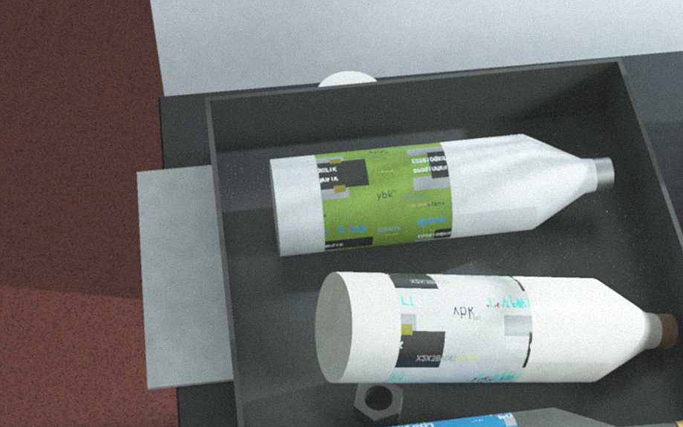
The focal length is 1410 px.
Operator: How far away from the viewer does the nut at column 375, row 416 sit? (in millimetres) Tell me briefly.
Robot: Around 1172 millimeters.
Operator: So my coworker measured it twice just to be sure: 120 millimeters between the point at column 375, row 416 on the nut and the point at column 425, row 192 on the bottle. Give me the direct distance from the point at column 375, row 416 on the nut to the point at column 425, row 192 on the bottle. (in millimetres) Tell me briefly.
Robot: You said it's 120 millimeters.
